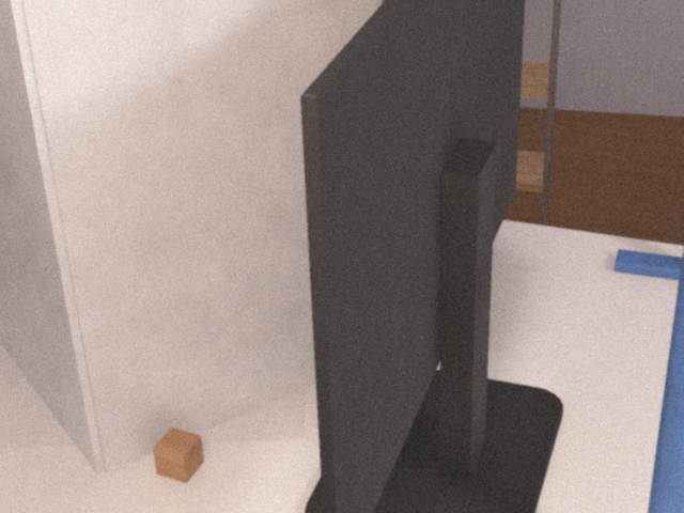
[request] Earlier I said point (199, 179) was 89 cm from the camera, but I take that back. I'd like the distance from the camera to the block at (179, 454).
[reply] The camera is 95 cm from the block at (179, 454).
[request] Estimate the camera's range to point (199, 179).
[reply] Approximately 90 cm.
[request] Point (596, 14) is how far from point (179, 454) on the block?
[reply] About 282 cm, straight-line.
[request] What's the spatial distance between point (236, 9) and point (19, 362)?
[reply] 42 cm or so.
